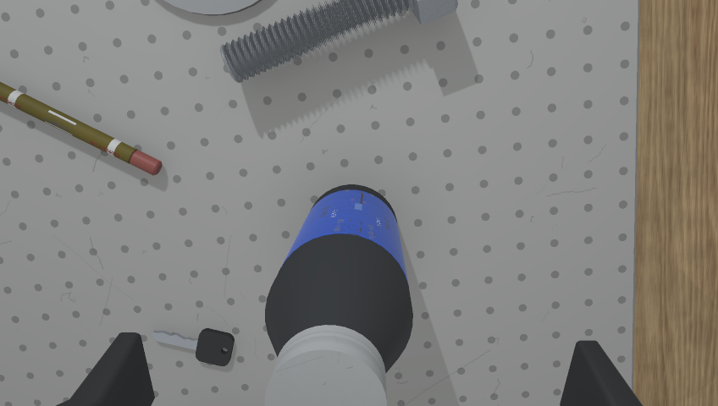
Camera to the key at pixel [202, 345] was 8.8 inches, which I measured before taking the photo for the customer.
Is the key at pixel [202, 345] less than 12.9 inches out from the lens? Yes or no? Yes.
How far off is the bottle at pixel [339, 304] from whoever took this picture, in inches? 4.3 inches.
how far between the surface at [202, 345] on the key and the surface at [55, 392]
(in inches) 3 inches.
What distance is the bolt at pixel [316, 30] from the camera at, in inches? 7.1 inches.
